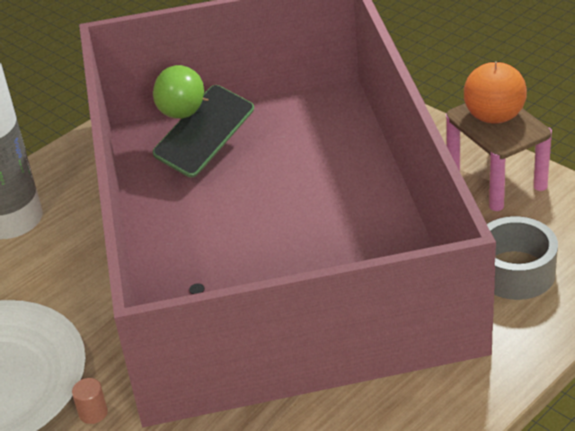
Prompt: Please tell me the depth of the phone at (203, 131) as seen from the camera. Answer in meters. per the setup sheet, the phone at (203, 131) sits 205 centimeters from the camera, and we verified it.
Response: 2.05

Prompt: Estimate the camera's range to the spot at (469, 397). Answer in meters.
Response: 1.63

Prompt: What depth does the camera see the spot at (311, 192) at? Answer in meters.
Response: 2

